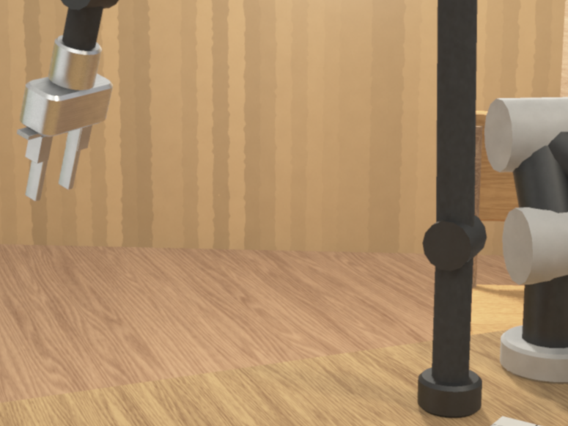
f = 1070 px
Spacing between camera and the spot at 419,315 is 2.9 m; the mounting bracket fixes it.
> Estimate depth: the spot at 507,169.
Around 1 m.
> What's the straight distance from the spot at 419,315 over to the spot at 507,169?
Around 1.93 m.
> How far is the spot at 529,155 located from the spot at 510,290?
Around 0.92 m.
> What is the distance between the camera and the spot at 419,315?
2.9 m.
